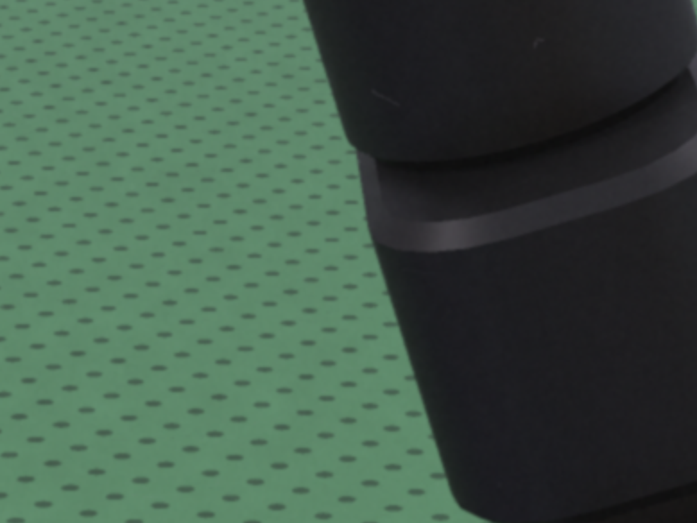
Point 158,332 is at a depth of 3691 millimeters.
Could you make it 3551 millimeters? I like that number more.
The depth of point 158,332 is 3691 millimeters.
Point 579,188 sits 576 millimeters from the camera.
